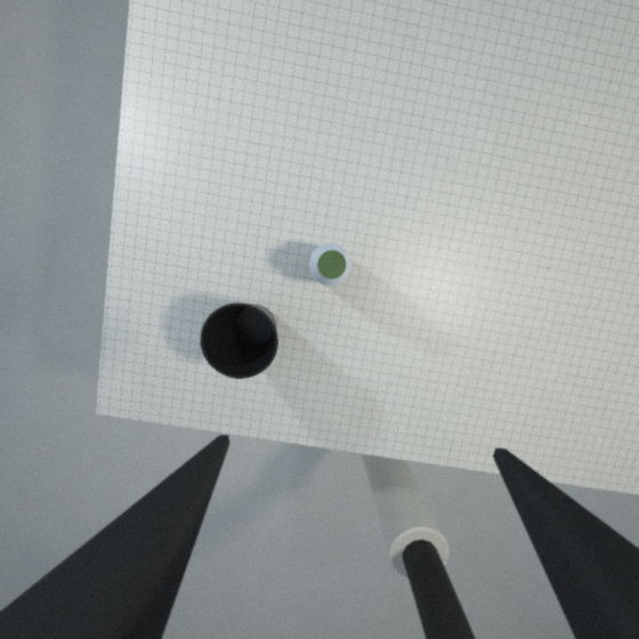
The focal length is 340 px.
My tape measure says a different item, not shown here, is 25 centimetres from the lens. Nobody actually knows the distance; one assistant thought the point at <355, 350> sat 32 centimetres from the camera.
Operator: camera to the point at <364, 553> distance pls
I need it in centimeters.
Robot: Approximately 129 centimetres.
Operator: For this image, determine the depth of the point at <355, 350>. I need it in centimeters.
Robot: Approximately 47 centimetres.
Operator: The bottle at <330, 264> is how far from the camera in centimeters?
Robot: Approximately 35 centimetres.
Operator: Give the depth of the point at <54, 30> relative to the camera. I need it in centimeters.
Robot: Approximately 99 centimetres.
